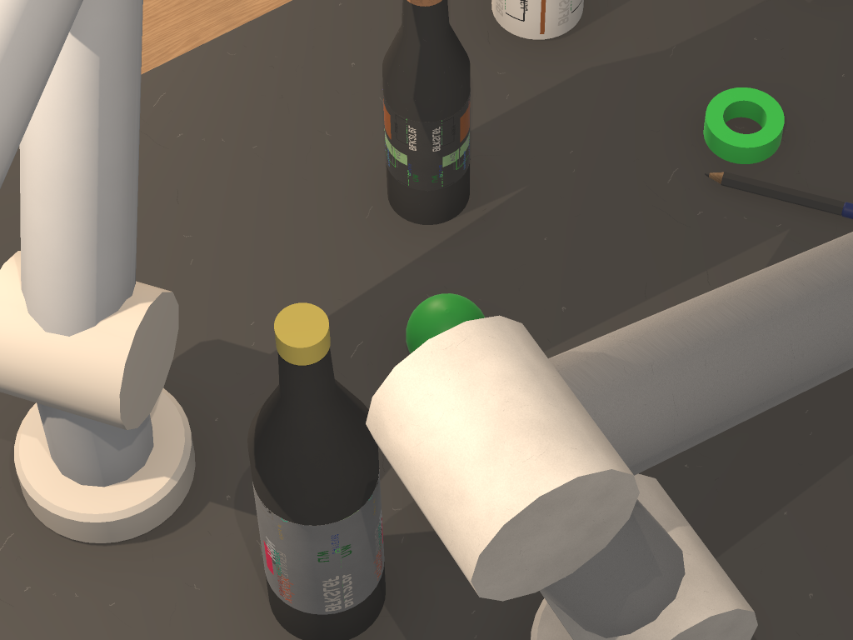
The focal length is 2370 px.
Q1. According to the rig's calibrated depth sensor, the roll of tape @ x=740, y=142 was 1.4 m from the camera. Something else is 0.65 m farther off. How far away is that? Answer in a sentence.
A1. It works out to 2.05 m.

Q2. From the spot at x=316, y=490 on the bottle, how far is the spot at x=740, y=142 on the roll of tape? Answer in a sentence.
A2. The spot at x=316, y=490 on the bottle and the spot at x=740, y=142 on the roll of tape are 0.42 m apart.

